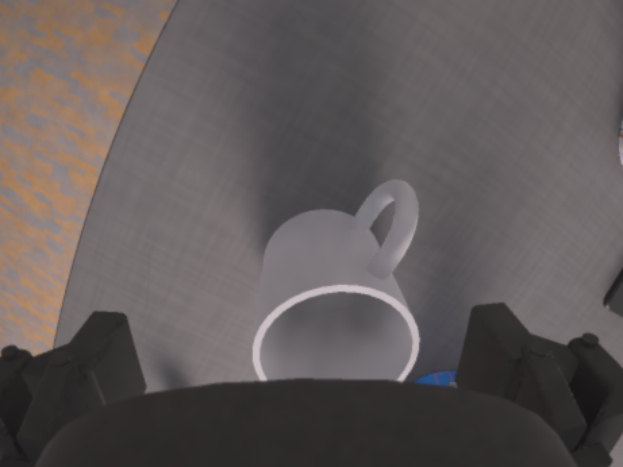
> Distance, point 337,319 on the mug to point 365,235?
Around 6.2 cm
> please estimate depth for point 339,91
Around 20 cm
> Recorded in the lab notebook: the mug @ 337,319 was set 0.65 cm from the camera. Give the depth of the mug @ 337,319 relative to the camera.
I think there's been a mix-up: it looks like 24 cm, not 0.65 cm.
